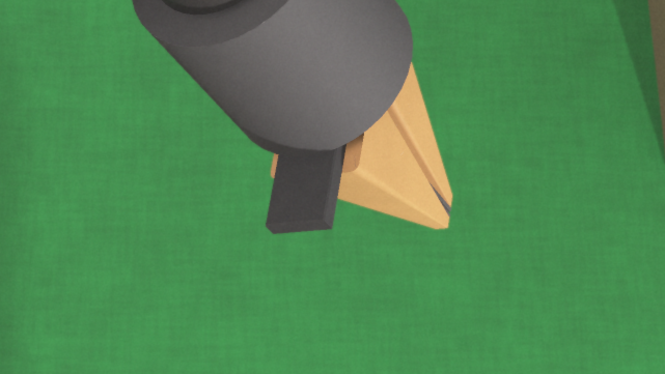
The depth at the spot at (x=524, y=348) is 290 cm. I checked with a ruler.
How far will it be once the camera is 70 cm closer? 220 cm
